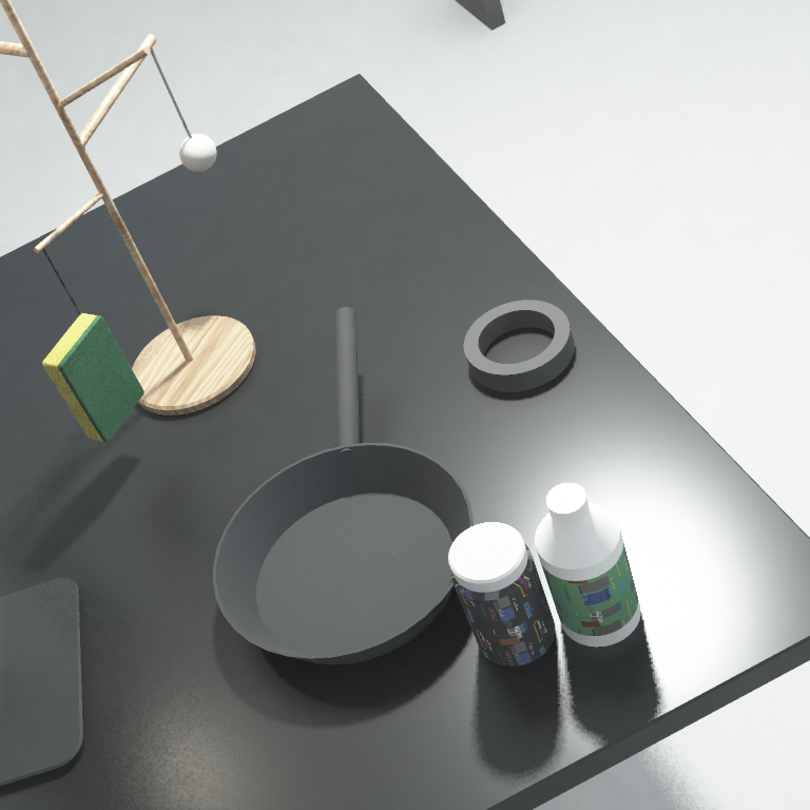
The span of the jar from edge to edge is 0.063 m.
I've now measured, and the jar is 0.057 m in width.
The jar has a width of 0.057 m.
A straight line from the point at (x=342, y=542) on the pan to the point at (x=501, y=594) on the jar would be 0.222 m long.
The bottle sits 0.969 m from the camera.
